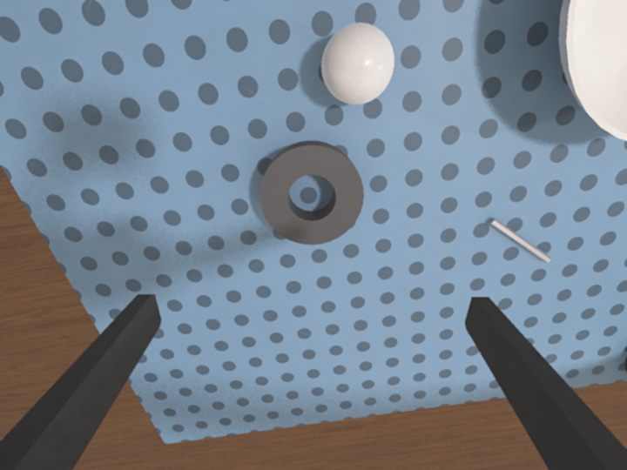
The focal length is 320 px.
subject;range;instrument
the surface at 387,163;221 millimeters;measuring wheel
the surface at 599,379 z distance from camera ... 322 millimeters.
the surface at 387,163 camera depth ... 221 millimeters.
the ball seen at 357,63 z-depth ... 159 millimeters.
